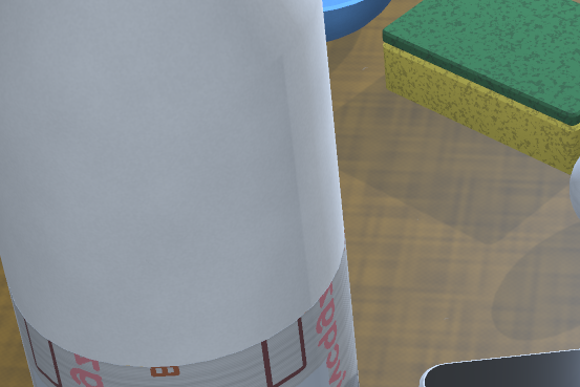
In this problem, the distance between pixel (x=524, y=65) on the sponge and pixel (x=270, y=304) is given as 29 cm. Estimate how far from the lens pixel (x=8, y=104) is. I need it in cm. ~38 cm
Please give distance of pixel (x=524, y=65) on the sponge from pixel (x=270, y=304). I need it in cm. 29 cm
